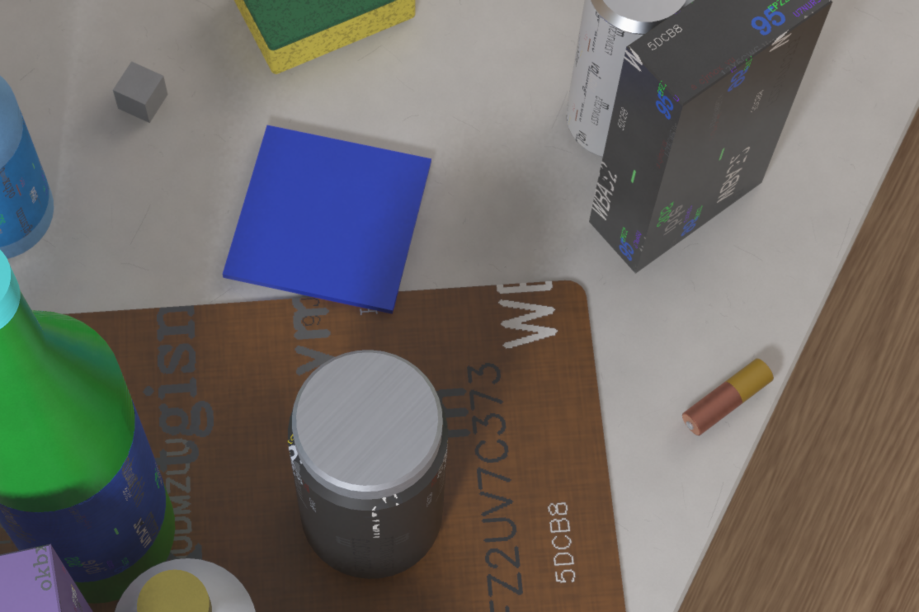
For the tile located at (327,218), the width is 9.2 cm.
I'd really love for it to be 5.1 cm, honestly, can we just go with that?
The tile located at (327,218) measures 9.2 cm across.
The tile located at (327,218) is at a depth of 97.3 cm.
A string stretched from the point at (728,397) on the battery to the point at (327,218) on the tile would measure 23 cm.
